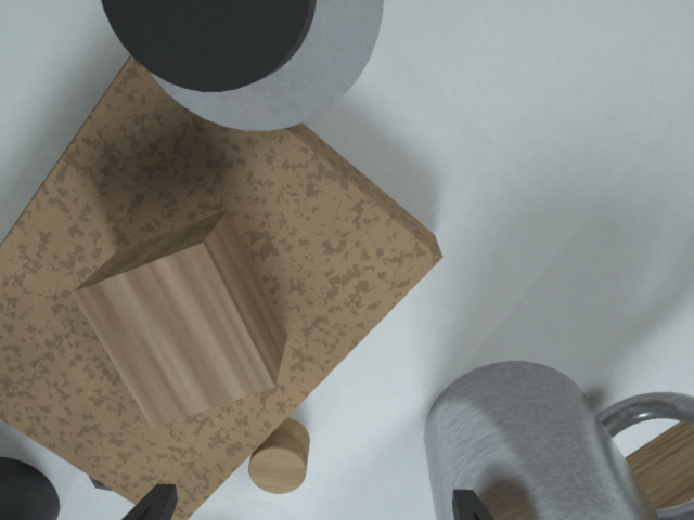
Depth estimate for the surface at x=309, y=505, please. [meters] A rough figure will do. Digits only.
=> 0.28
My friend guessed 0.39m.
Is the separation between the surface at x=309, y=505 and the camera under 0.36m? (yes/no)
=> yes
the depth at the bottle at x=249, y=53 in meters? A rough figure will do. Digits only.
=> 0.09
